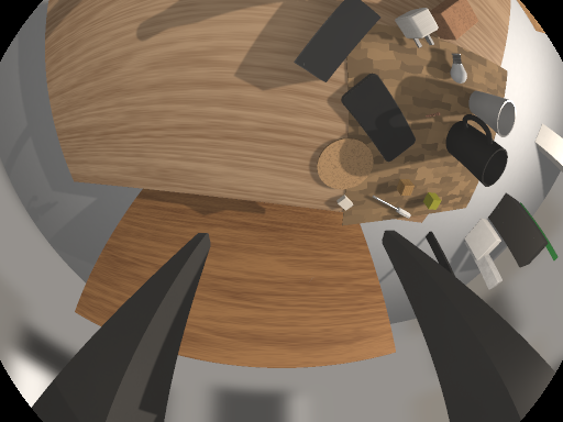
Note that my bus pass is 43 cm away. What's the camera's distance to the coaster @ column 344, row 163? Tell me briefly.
31 cm, roughly.
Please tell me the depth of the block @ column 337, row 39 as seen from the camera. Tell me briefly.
Its depth is about 16 cm.
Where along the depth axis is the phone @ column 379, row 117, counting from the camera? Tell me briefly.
I'd estimate 24.8 cm.
